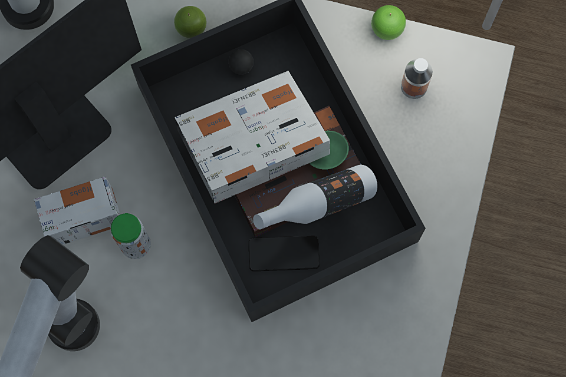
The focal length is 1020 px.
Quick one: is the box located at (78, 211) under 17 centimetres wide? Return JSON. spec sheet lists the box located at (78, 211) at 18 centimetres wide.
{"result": false}
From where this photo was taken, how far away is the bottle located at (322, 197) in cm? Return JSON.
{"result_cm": 225}
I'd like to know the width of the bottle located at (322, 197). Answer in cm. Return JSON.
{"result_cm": 8}
